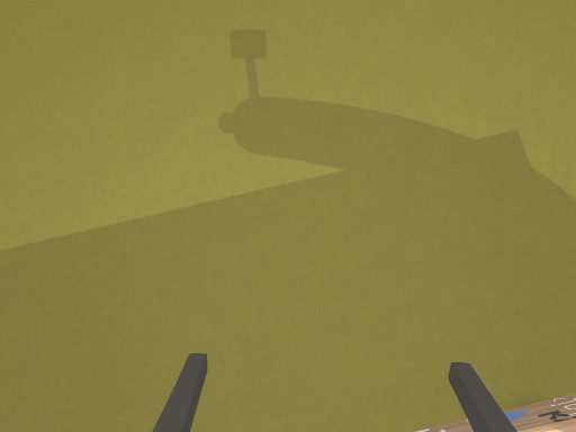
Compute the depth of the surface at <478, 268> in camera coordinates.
784 mm

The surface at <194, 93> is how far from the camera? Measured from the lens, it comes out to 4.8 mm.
It looks closer to 875 mm, so I'd double-check that 4.8 mm.

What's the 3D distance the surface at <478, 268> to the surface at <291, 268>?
400 mm

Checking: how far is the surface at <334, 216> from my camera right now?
814 mm

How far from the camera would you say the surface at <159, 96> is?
877 mm

